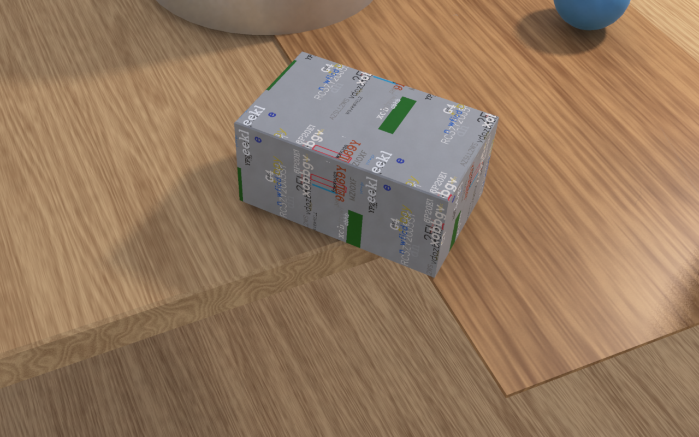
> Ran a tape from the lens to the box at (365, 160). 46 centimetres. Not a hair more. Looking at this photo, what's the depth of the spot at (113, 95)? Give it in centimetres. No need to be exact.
60 centimetres from the camera.
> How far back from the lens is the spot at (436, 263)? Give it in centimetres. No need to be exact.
It's 48 centimetres away.
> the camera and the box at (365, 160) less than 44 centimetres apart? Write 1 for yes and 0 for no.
0
